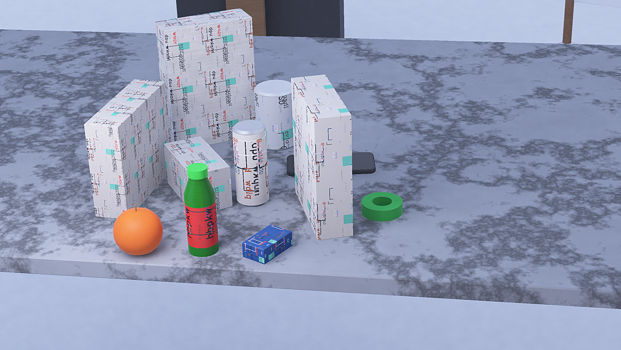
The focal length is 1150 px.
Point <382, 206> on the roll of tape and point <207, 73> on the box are 1.4 feet apart.
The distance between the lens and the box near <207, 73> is 6.6 feet.
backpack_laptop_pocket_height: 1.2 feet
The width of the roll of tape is 0.2 feet.
